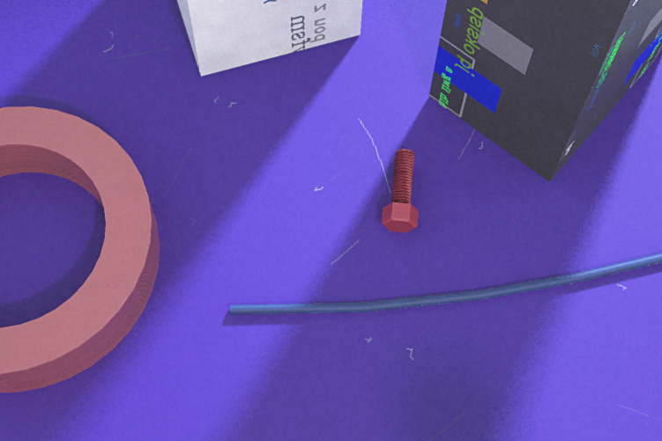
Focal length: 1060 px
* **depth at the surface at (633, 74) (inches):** 17.2
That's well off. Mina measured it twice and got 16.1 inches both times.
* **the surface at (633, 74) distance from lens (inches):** 16.1
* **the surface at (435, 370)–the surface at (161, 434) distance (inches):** 3.9
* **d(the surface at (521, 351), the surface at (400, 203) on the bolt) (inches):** 2.7
